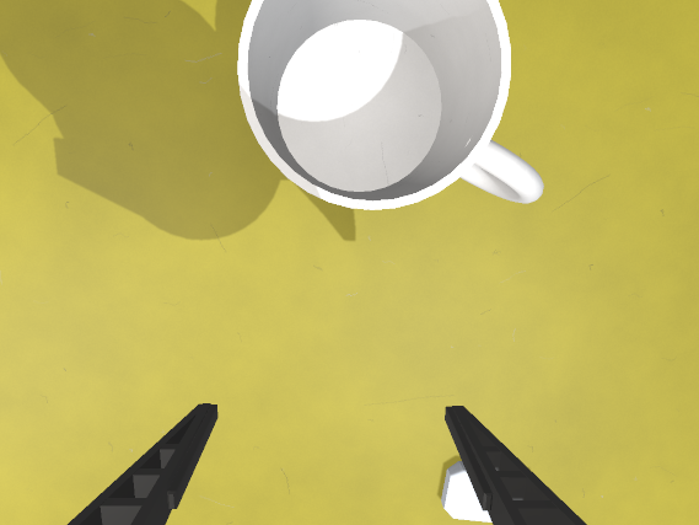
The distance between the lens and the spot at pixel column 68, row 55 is 0.22 m.
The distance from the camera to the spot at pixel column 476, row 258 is 0.25 m.
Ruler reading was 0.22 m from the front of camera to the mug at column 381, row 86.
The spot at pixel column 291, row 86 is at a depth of 0.22 m.
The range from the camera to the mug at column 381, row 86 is 0.22 m.
